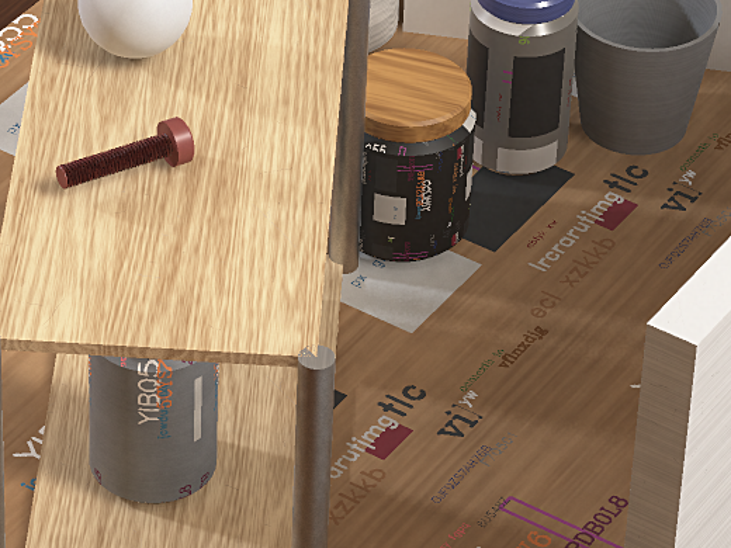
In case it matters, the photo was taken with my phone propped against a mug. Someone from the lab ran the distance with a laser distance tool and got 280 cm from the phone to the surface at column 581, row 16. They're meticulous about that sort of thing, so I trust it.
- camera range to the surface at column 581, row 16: 280 cm
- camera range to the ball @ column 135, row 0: 231 cm
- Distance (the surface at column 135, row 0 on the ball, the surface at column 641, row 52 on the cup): 52 cm
